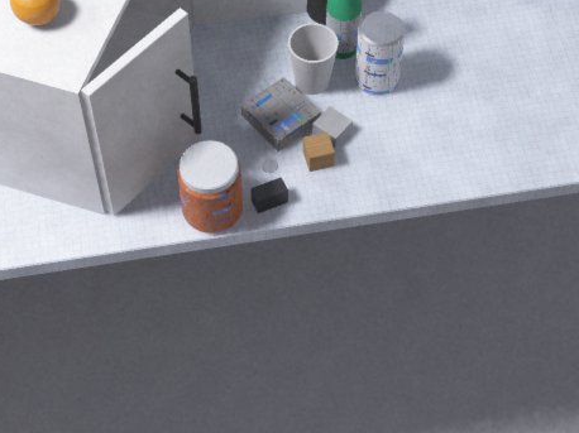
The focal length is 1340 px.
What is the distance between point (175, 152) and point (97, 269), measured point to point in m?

1 m.

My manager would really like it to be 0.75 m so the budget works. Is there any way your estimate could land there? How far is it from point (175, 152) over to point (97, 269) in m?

1 m.

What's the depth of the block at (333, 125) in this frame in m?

1.92 m.

